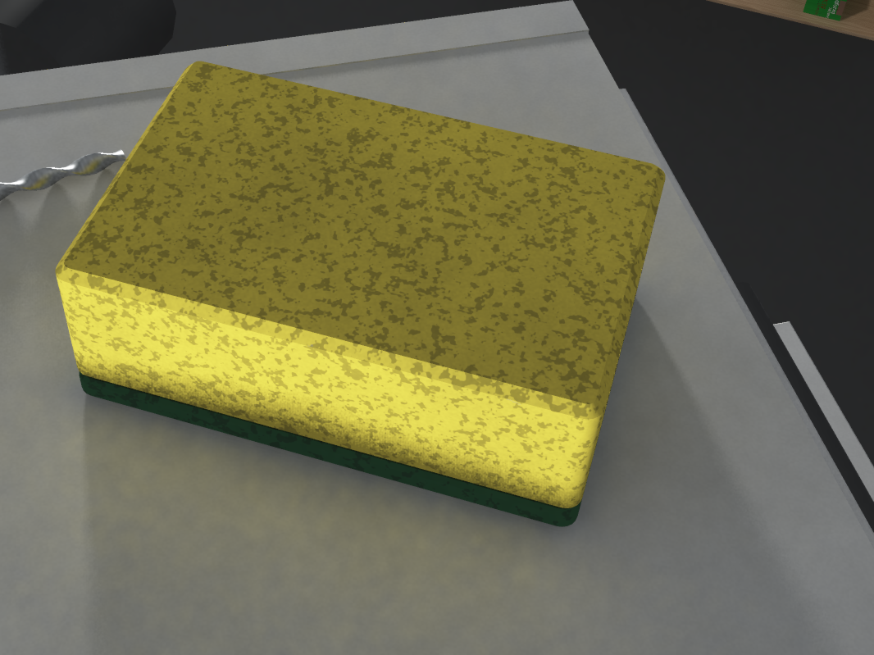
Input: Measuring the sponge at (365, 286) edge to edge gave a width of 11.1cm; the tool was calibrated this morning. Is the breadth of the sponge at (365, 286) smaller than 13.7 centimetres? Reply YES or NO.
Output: YES
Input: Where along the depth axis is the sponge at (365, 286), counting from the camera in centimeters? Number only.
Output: 26.7
